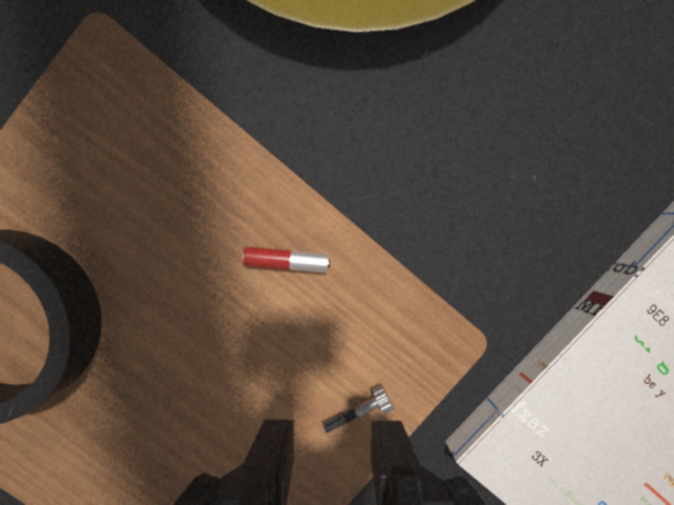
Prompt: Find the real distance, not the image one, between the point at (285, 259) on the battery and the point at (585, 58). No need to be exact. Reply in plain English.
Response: They're about 19 cm apart.

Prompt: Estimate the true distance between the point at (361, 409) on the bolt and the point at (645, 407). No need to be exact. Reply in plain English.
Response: That's roughly 15 cm.

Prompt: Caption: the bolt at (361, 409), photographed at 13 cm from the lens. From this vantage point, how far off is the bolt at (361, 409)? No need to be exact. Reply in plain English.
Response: No need to estimate: it's 13 cm.

